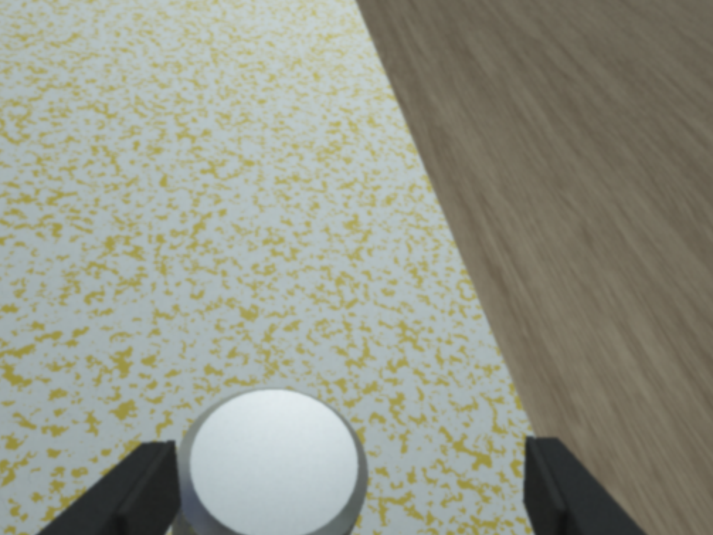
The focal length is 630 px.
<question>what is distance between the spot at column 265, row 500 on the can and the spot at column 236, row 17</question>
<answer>66.3 cm</answer>
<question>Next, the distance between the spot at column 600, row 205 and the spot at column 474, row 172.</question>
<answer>42.4 cm</answer>
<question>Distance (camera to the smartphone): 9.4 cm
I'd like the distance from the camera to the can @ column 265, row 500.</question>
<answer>16.3 cm</answer>
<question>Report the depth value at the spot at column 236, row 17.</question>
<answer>71.9 cm</answer>
